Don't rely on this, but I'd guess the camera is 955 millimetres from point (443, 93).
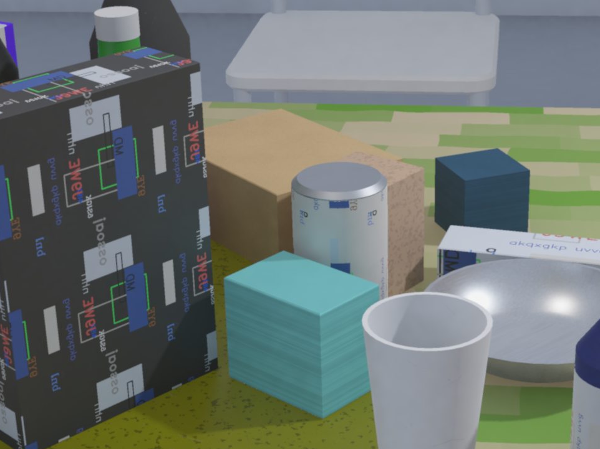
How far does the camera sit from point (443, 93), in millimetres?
2228 millimetres
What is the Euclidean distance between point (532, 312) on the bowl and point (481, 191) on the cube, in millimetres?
149 millimetres
